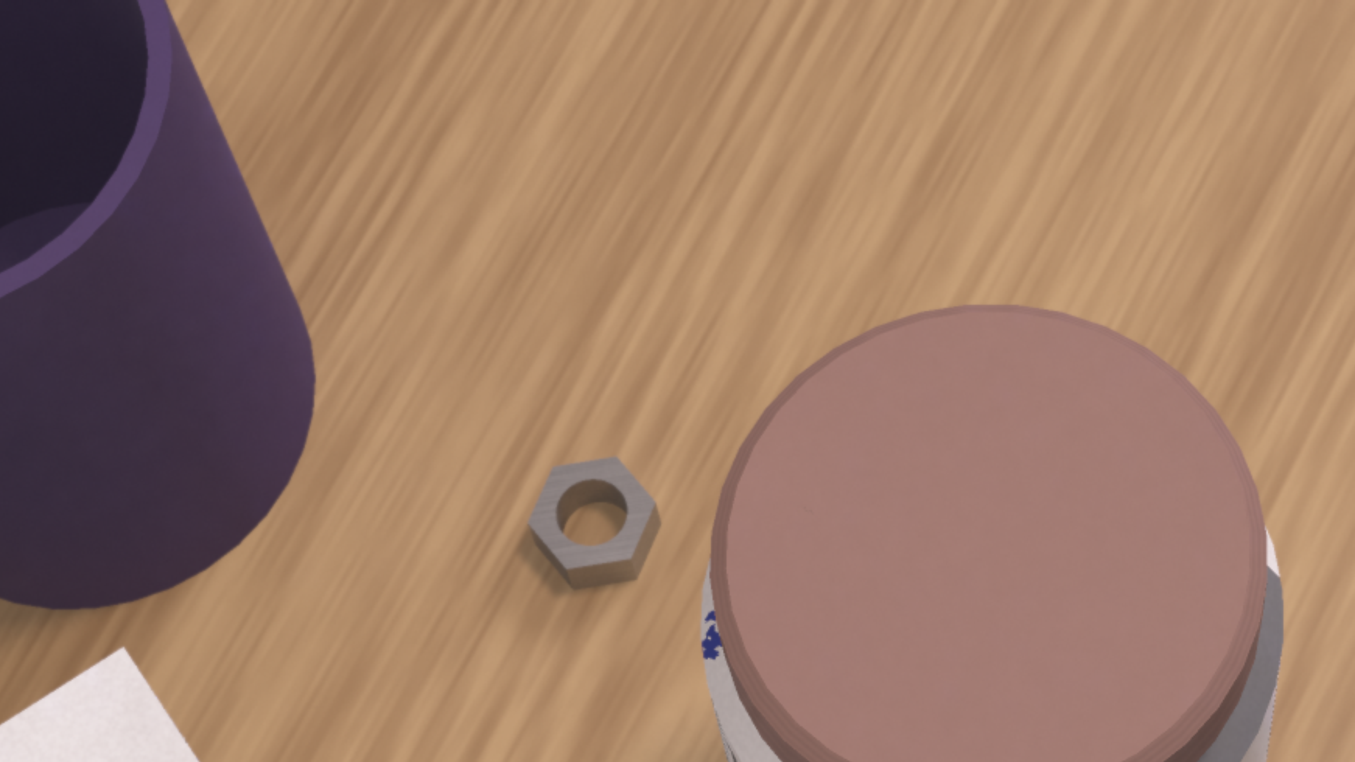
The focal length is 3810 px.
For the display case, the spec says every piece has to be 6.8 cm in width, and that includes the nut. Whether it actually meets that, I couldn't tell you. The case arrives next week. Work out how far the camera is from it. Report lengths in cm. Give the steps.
Physical size ~ 1.8 cm
Edges: (533, 533), (657, 512)
Size in pixels = sqrt((657 - 533)**2 + (533 - 512)**2) = 126 px
Distance = focal length * physical size / size in pixels = 3810 * 1.8 / 126 = 54.4 cm
